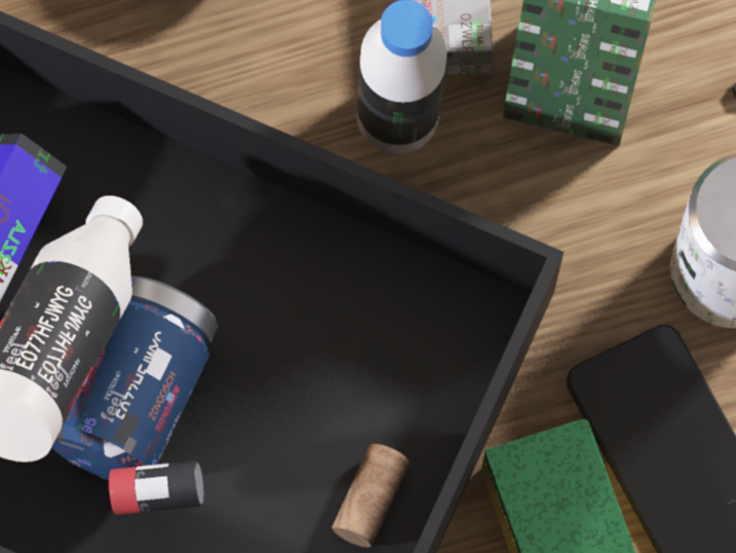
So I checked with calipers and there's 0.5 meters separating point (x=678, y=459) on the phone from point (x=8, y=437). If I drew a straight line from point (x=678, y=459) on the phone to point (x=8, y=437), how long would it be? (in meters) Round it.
0.5 meters
